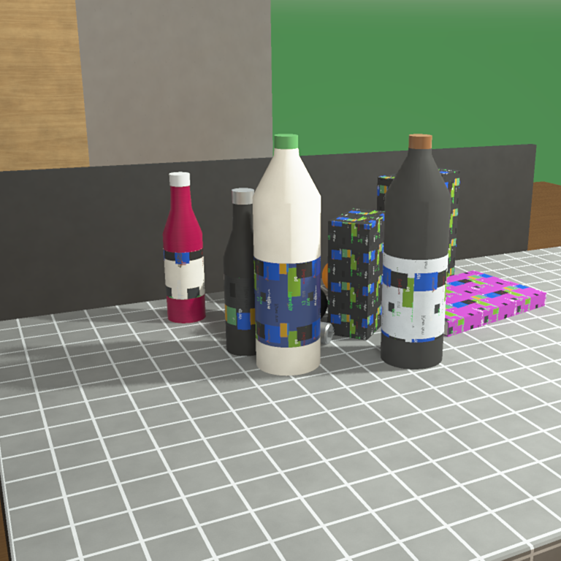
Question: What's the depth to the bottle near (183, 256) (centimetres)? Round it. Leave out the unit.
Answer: 115

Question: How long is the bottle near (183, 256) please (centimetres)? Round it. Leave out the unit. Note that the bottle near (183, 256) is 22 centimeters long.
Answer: 22

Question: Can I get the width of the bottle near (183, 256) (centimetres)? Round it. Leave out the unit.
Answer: 5

